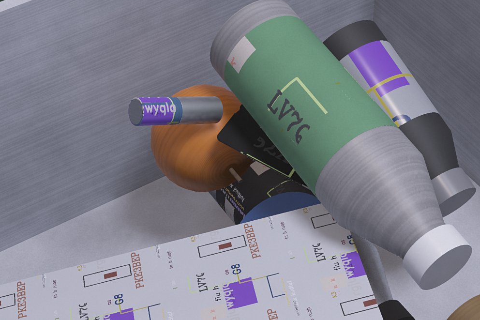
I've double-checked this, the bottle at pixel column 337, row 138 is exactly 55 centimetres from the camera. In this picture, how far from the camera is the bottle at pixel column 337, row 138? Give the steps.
Depth = 55.0 cm (your figure)
There's nothing to calculate: the depth is 55.0 cm.
